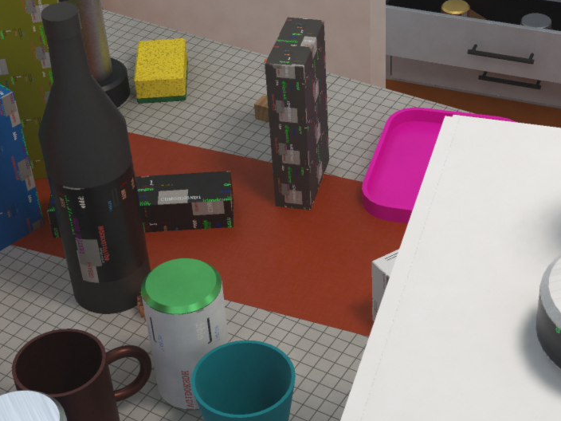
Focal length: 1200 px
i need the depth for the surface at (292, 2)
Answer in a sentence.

The camera is 243.8 cm from the surface at (292, 2).

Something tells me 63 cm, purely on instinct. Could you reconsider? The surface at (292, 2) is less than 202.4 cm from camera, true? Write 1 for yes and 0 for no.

0

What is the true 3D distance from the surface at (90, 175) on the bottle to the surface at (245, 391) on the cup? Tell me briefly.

Roughly 22.6 cm.

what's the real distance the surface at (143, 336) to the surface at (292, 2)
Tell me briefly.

About 144.5 cm apart.

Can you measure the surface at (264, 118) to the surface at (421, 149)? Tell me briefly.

Roughly 18.6 cm in a straight line.

